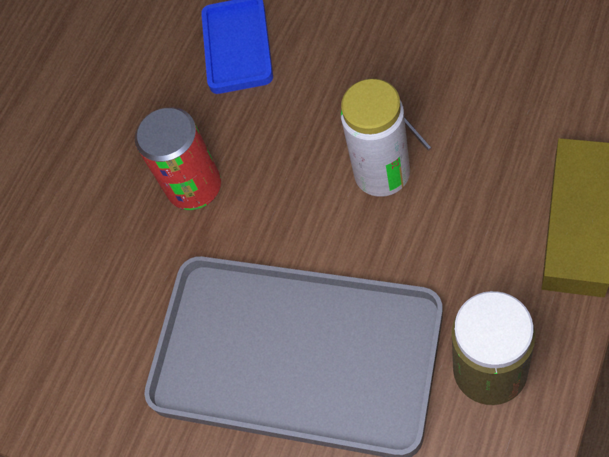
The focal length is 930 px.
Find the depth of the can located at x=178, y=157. The can located at x=178, y=157 is at a depth of 37.9 inches.
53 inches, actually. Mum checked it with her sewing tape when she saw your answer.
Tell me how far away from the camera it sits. In camera coordinates, the can located at x=178, y=157 has a depth of 53 inches.
